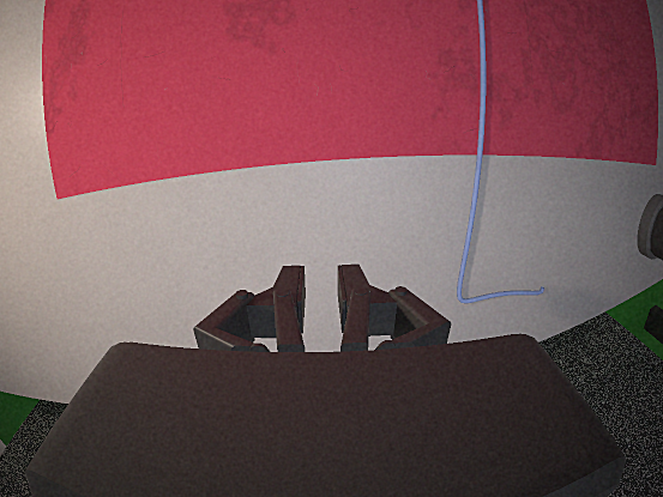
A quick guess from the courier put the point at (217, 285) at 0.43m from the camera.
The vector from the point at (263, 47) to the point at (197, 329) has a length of 0.201m.
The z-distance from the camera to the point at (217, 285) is 0.263m.
